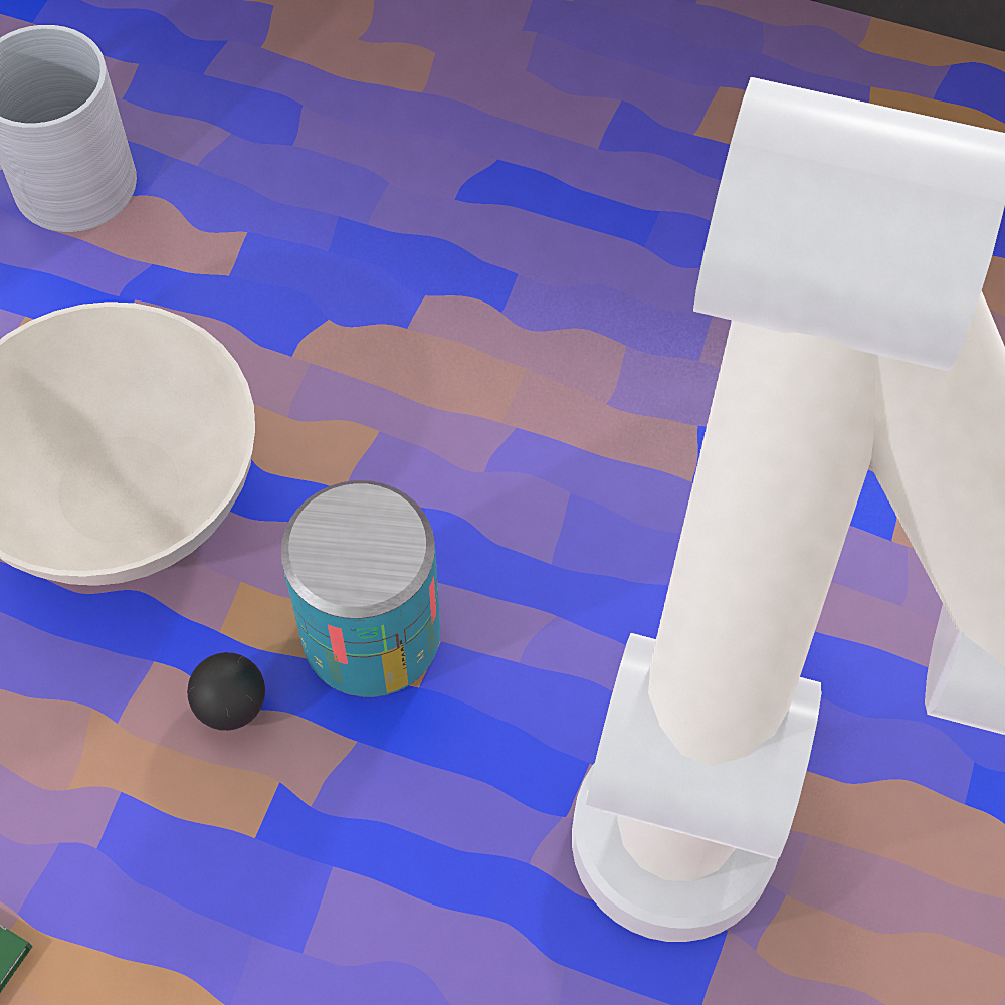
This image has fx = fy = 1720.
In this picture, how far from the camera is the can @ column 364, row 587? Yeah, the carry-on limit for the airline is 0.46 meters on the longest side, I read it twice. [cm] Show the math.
Actual span ≈ 7.2 cm
Edge pixels: (290, 593), (437, 584)
Span in the image = √((437 − 290)² + (593 − 584)²) = 147 px
Distance = focal length × actual span ÷ span in the image = 1720 × 7.2 ÷ 147 = 84.2 cm
